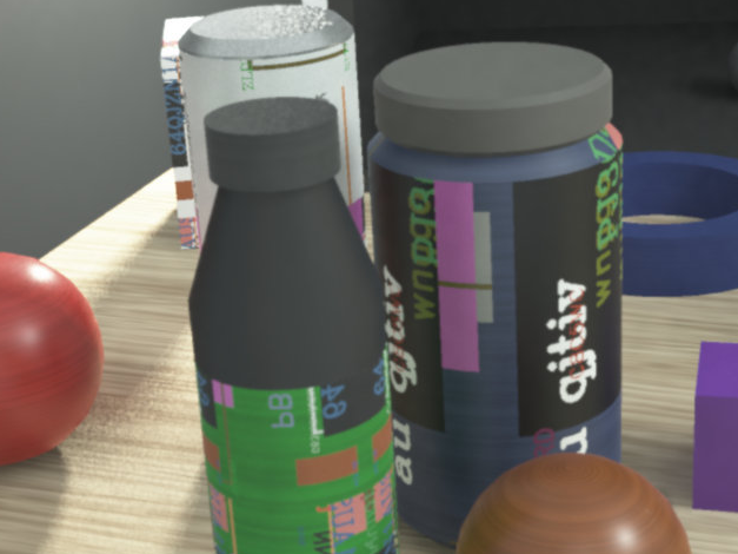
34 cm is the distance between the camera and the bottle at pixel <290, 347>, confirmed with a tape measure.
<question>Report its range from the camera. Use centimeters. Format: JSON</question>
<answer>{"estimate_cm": 34}</answer>
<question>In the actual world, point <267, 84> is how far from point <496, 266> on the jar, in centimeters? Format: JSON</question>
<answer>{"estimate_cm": 9.5}</answer>
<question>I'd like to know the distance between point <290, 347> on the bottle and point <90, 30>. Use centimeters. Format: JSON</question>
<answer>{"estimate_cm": 82.3}</answer>
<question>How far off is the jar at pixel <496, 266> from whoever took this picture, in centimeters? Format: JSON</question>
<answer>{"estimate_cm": 39.1}</answer>
